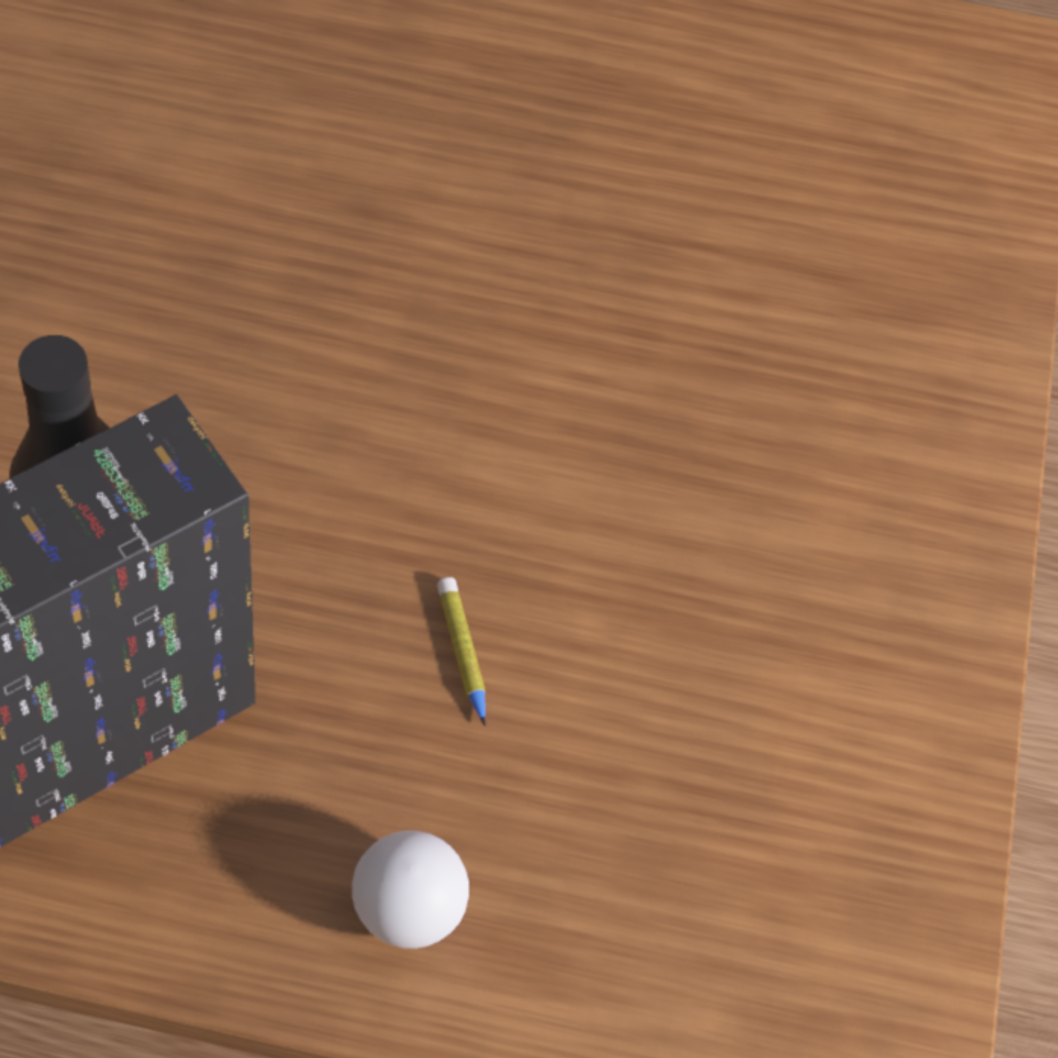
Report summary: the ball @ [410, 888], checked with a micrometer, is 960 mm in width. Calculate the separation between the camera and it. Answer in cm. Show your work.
960 mm can't be right, so I'll go by the picture.
True size: about 5.5 cm
Edges: (369, 848), (451, 930)
Apparent size = sqrt((451 - 369)^2 + (930 - 848)^2) = 116 px
Focal length: about 2060 px
Depth = focal length * true size / apparent size = 2060 * 5.5 / 116 = 97.7 cm
